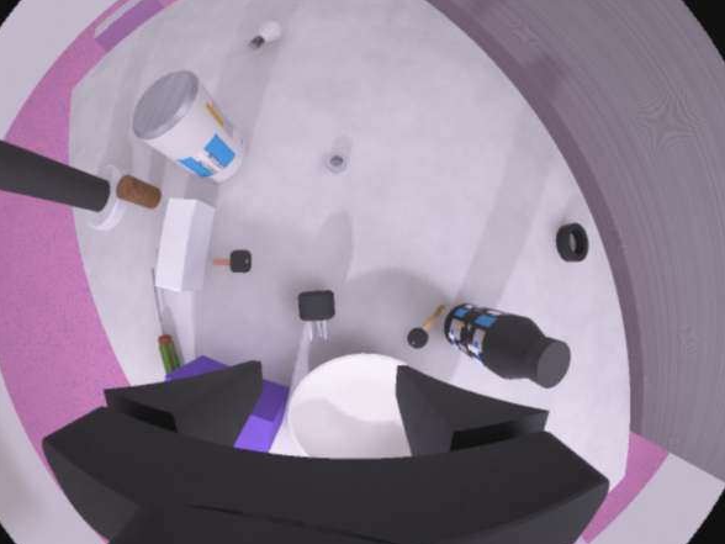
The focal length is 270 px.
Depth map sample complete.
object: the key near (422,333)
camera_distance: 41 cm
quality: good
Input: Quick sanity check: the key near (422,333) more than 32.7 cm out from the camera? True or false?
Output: true
